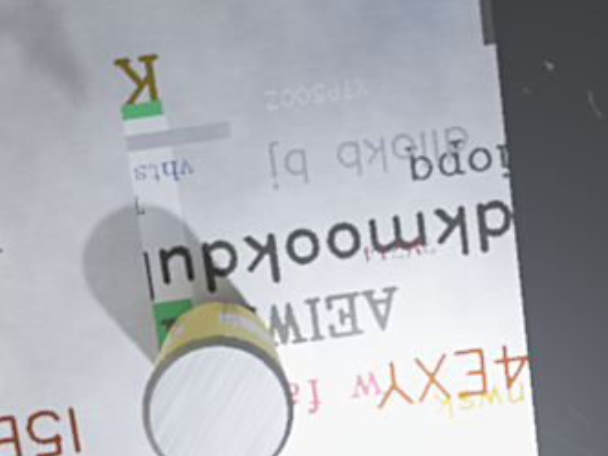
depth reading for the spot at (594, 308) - 45 centimetres
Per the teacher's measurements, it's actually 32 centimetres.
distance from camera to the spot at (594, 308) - 32 centimetres
